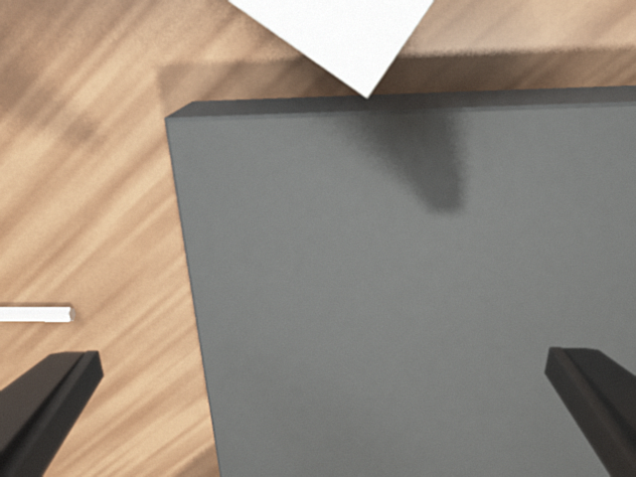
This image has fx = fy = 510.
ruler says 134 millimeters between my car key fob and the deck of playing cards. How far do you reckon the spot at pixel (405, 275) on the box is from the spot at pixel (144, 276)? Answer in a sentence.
The spot at pixel (405, 275) on the box and the spot at pixel (144, 276) are 78 millimeters apart.
